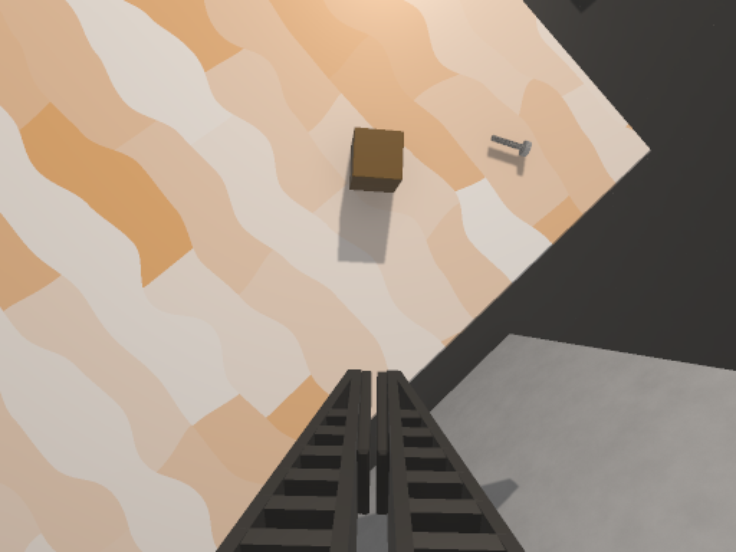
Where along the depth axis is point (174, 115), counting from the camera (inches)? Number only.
14.4

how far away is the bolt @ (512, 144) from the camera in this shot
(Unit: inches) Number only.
15.4

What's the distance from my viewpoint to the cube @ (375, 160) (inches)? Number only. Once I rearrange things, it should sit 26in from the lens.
13.4

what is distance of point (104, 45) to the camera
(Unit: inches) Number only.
14.3

